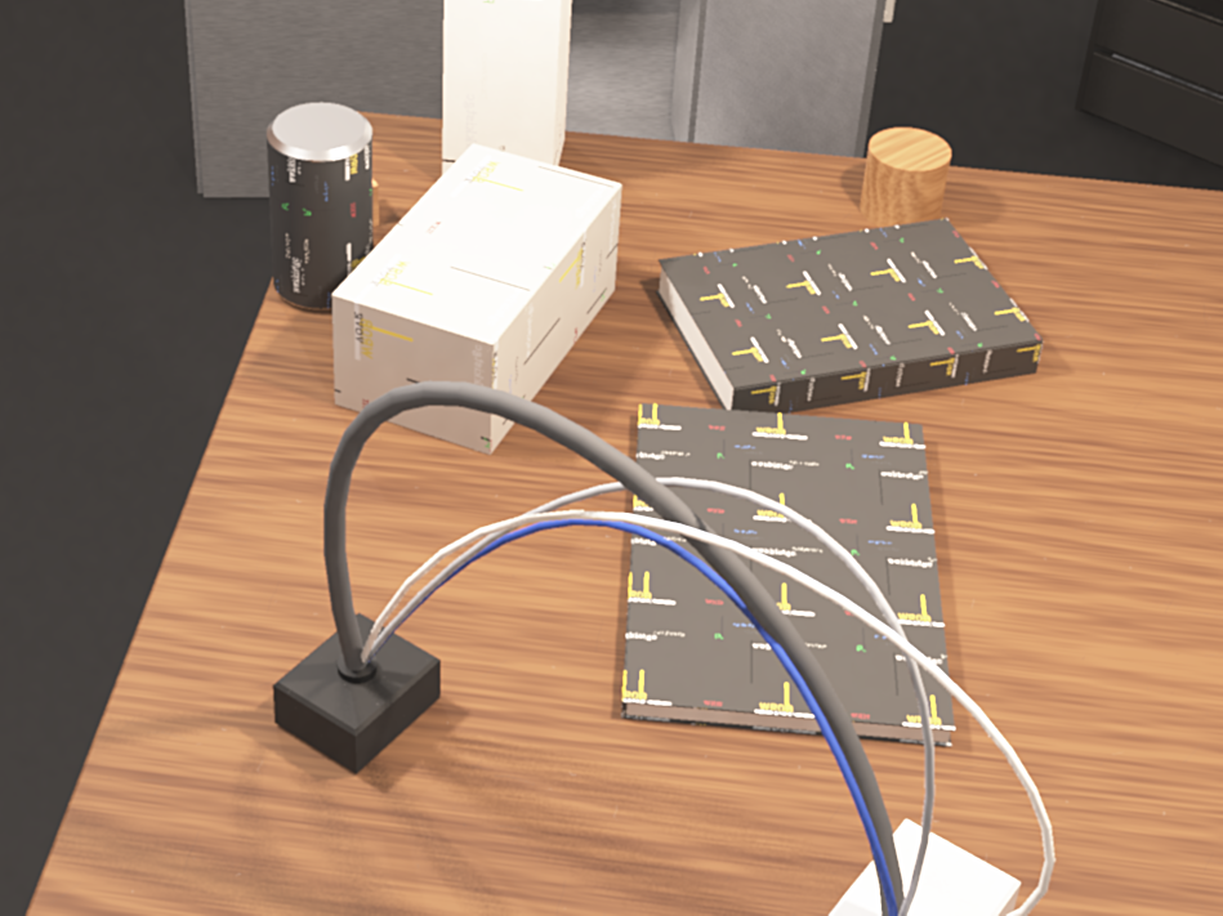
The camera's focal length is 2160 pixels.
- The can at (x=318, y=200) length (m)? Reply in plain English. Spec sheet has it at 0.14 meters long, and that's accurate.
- The span of the can at (x=318, y=200) along its longest direction is 0.14 meters.
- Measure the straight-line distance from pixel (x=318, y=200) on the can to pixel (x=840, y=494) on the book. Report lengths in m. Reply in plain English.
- The direct distance between pixel (x=318, y=200) on the can and pixel (x=840, y=494) on the book works out to 0.39 meters.
